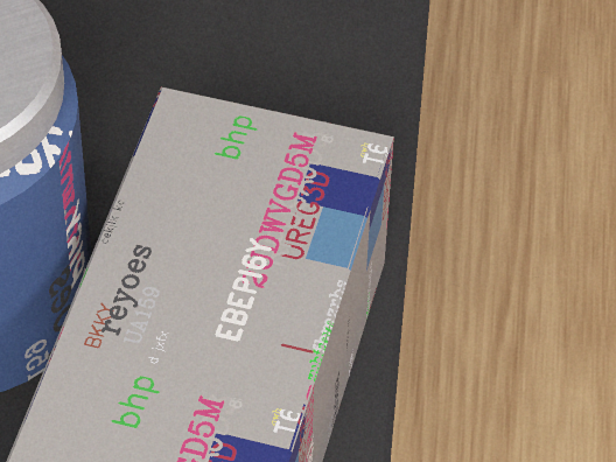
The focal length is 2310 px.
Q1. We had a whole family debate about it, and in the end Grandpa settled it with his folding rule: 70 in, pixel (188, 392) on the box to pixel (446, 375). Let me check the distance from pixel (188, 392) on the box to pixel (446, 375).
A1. 70 in

